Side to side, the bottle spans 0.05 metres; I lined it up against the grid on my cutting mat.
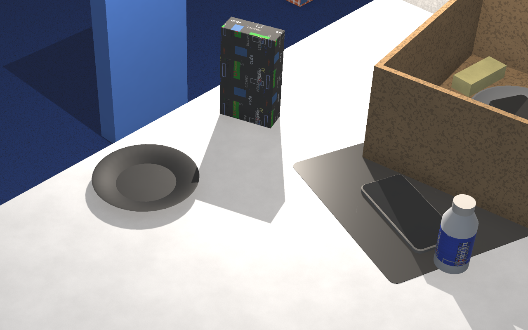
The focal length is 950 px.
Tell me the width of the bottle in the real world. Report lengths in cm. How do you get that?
Actual size = 5.0 cm (given)
So the width is 5.0 cm.
